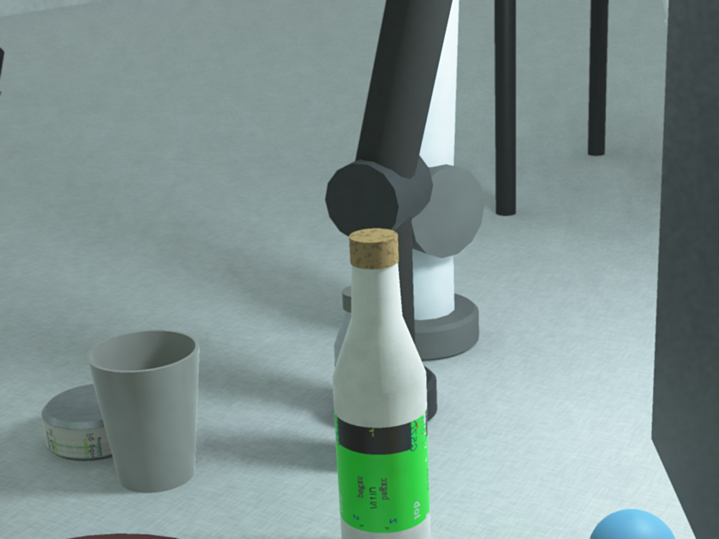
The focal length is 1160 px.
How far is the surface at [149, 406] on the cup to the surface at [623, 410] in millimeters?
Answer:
Around 404 millimetres, point to point.
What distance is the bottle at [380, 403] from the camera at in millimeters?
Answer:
715 millimetres from the camera.
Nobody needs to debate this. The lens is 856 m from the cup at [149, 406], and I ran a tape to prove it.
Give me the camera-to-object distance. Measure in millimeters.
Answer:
I think there's been a mix-up: it looks like 856 millimetres, not 856 m.
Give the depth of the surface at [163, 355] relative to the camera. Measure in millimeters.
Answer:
Its depth is about 924 millimetres.
